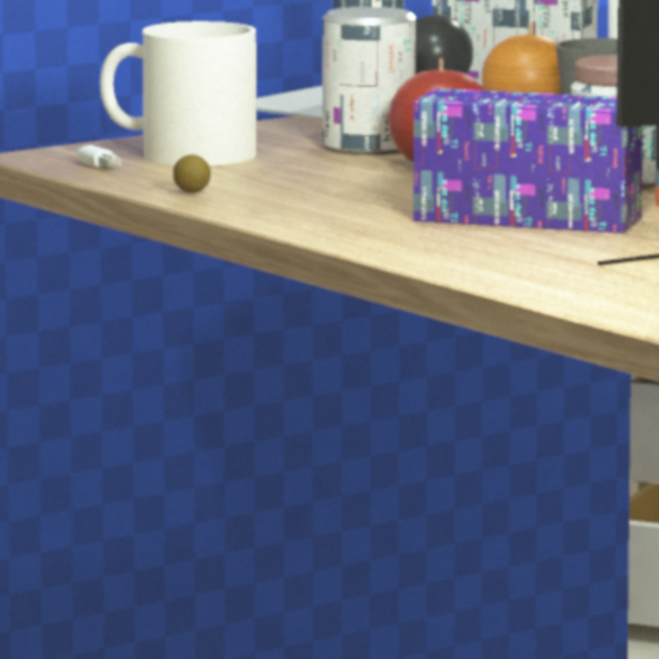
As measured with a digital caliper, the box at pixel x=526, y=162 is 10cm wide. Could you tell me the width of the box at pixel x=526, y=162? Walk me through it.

Physical size = 10.0 cm, as given
There's nothing to calculate: the width is 10.0 cm.
